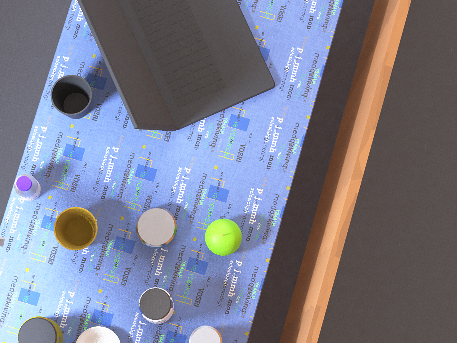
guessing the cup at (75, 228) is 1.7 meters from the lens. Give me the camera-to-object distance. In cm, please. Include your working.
True size ≈ 8.9 cm
Edge pixels: (53, 228), (97, 228)
Size in the image = 97 − 53 = 44 px
Focal length ≈ 1340 px
Depth = focal length × true size ÷ size in the image = 1340 × 8.9 ÷ 44 = 271.0 cm
